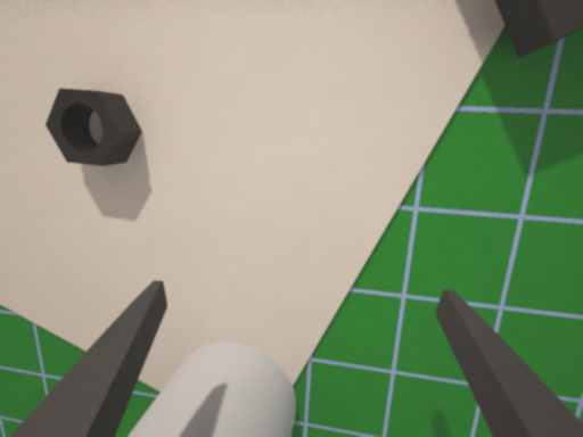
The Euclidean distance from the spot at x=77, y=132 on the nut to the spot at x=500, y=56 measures 22.3 centimeters.
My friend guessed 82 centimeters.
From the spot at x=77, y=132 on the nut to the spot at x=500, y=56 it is 22.3 centimeters.
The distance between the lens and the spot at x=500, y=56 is 15.8 centimeters.
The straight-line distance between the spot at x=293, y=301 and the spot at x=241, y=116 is 11.1 centimeters.
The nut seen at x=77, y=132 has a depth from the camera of 19.3 centimeters.
